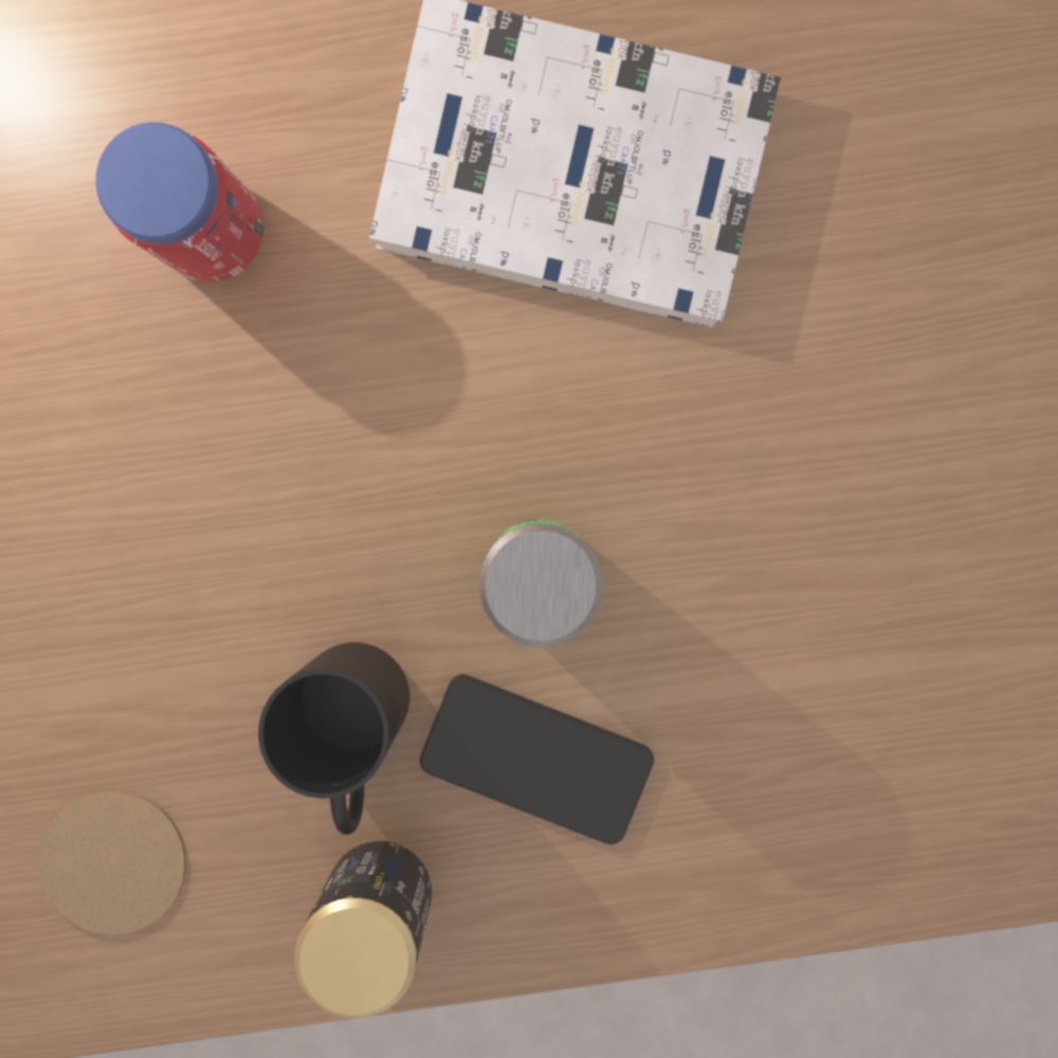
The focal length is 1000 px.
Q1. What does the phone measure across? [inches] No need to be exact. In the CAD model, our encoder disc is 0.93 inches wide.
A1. 3 inches

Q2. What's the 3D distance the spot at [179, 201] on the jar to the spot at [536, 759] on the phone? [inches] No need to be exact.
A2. 17 inches

